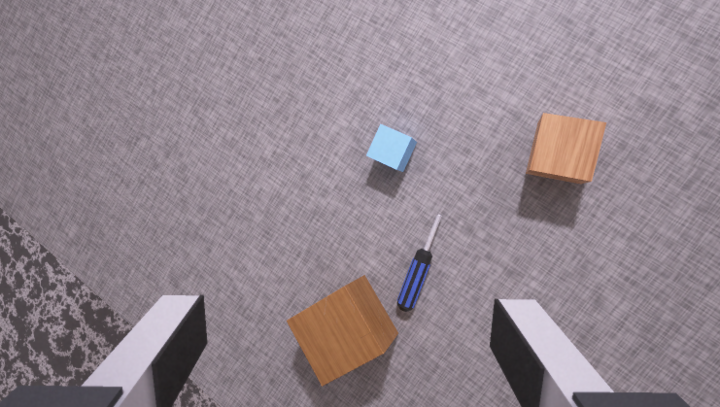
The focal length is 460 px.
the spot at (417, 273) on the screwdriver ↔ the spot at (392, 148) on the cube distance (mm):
100
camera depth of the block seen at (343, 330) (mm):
335
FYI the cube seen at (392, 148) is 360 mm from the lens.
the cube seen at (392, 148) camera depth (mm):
360
